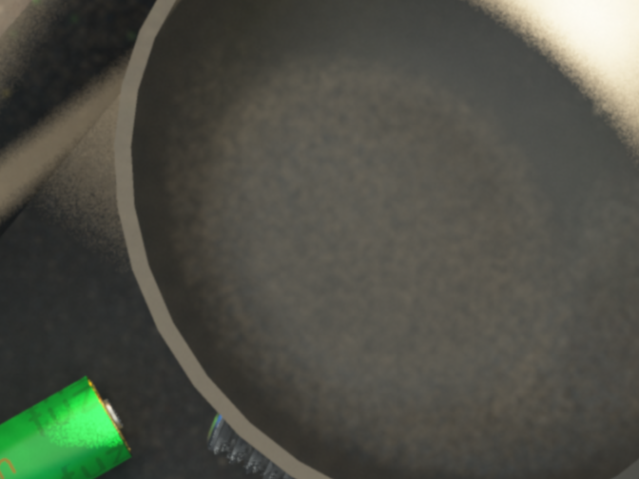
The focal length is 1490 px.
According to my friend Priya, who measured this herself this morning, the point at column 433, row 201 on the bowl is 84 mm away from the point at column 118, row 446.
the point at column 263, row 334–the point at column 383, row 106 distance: 56 mm
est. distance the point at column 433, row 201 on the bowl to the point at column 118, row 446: 84 mm
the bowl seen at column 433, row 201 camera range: 300 mm
